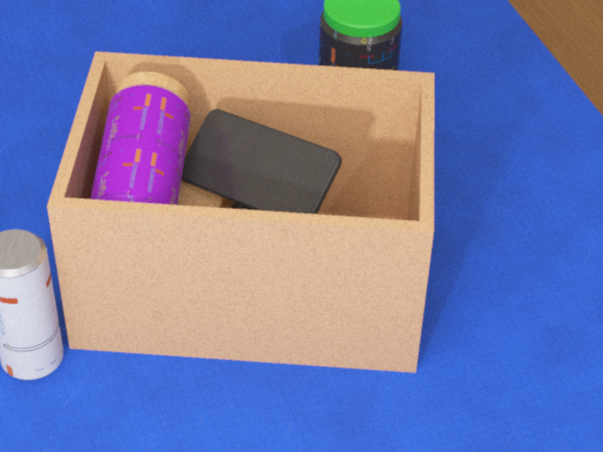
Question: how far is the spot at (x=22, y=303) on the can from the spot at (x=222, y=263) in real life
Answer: 16.2cm.

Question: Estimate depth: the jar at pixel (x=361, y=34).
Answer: 132.2cm.

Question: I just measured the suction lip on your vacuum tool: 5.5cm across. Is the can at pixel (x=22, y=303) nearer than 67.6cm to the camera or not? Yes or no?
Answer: No.

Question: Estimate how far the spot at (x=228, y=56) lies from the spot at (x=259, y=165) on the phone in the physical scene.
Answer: 37cm.

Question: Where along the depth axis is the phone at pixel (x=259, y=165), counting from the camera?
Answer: 109.8cm.

